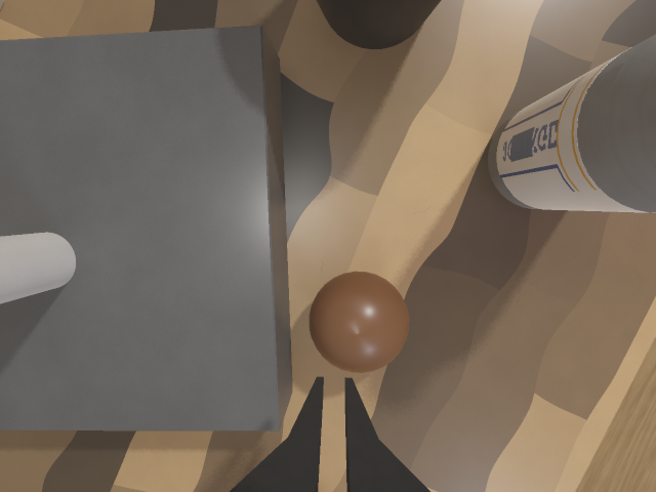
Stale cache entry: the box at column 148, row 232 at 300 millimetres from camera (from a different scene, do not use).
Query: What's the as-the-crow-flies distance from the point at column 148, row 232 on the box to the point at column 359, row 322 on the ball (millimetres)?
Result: Around 107 millimetres.
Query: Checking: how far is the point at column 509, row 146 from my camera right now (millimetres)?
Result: That's 204 millimetres.
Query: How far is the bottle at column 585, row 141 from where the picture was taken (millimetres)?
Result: It's 138 millimetres away.
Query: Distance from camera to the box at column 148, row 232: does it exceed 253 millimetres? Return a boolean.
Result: False
